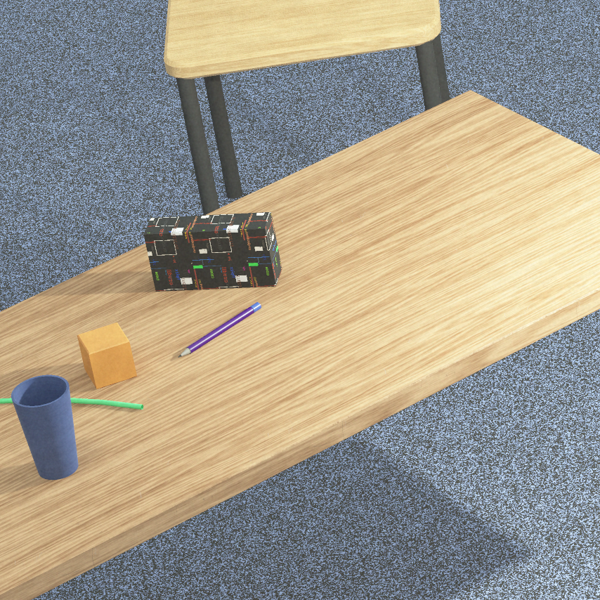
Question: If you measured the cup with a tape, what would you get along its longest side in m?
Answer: 0.12 metres

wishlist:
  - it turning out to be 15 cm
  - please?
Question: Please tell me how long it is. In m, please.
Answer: 0.12 metres

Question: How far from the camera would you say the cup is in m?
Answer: 4.02 metres

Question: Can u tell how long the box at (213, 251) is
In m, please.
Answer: 0.17 metres

